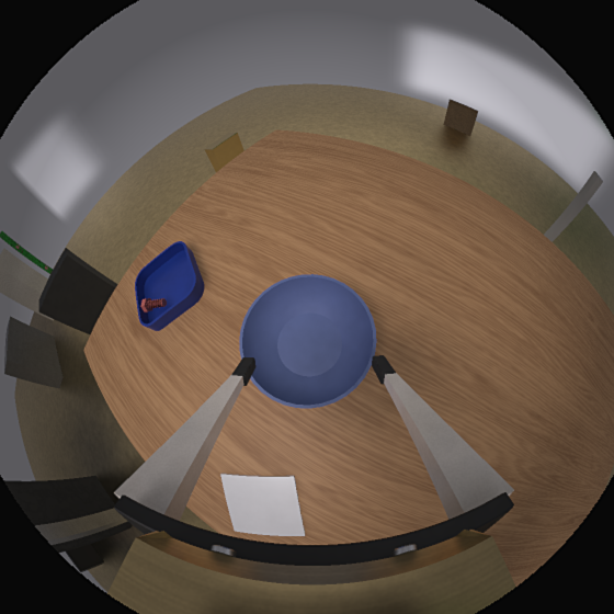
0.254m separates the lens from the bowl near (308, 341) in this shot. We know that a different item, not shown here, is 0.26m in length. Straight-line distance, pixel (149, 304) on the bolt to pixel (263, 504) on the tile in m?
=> 0.335m
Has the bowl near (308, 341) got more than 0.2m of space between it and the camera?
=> yep
